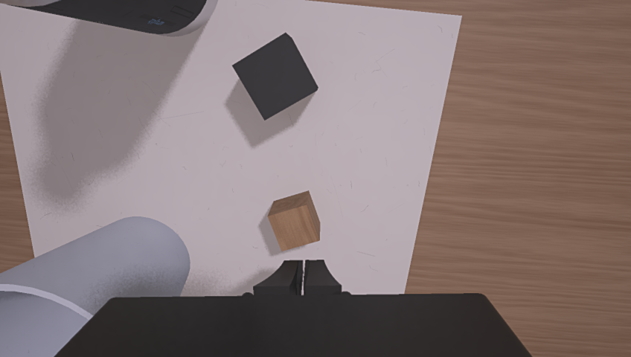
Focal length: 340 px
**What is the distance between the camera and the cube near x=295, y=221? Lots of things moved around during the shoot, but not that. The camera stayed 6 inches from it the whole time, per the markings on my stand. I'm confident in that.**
6 inches

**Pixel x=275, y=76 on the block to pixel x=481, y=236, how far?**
around 5 inches

